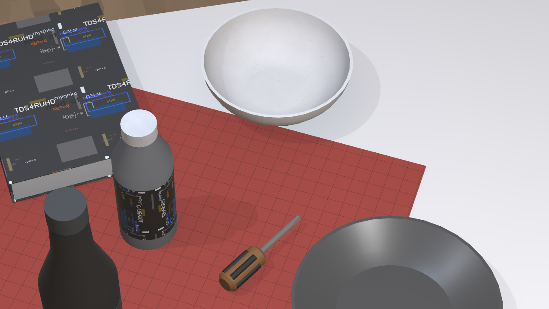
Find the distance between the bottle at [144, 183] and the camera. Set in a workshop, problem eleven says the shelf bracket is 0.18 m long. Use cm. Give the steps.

Actual size ~ 5.1 cm
Edges: (113, 182), (173, 176)
Size in the image = sqrt((173 - 113)**2 + (182 - 176)**2) = 60 px
Focal length ~ 1330 px
Depth = focal length * actual size / size in the image = 1330 * 5.1 / 60 = 113.0 cm
